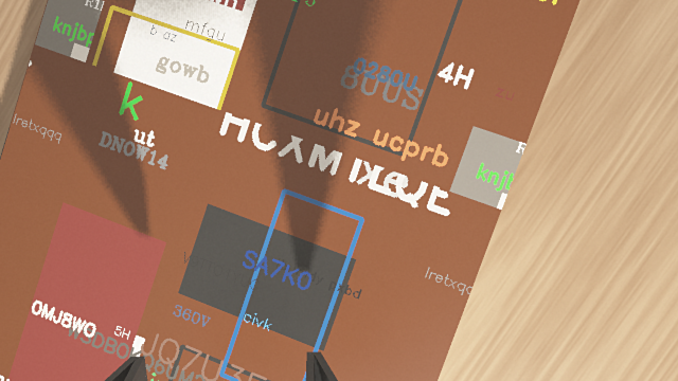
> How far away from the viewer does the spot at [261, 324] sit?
About 20.6 cm.
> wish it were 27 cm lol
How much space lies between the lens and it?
Close to 20.6 cm.
